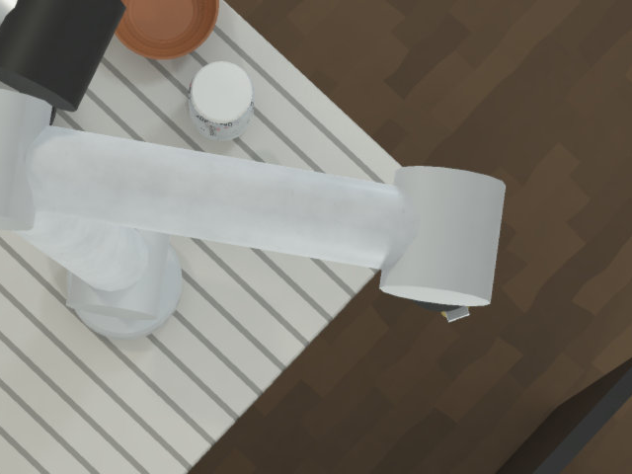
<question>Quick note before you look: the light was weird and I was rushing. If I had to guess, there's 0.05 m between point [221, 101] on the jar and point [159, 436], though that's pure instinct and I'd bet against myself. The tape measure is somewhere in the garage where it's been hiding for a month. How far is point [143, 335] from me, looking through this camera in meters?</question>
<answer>3.04 m</answer>
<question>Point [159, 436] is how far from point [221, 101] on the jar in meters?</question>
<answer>0.38 m</answer>
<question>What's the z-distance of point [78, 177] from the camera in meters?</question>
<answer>2.3 m</answer>
